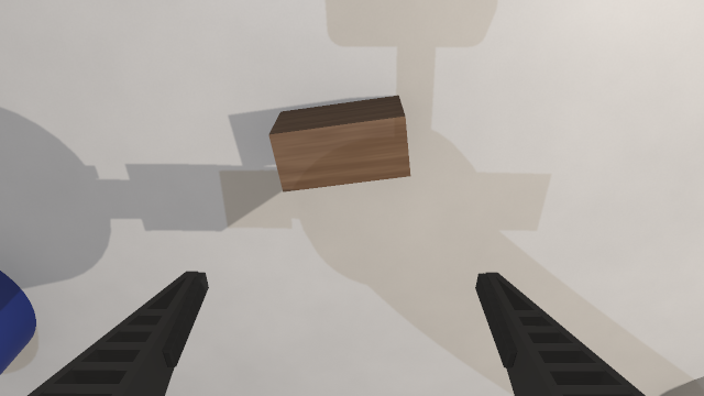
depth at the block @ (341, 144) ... 17 centimeters.
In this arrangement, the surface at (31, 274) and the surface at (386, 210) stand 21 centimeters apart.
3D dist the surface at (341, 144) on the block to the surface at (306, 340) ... 15 centimeters.
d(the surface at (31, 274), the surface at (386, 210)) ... 21 centimeters.
